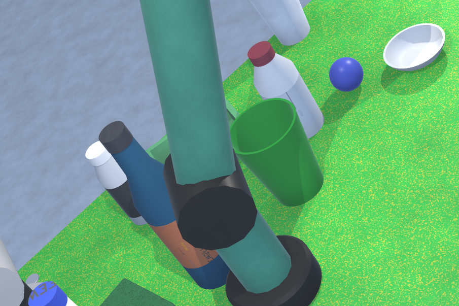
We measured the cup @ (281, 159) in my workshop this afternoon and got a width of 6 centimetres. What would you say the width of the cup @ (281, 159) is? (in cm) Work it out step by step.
Actual span ~ 6.0 cm, as given
There's nothing to calculate: the width is 6.0 cm.
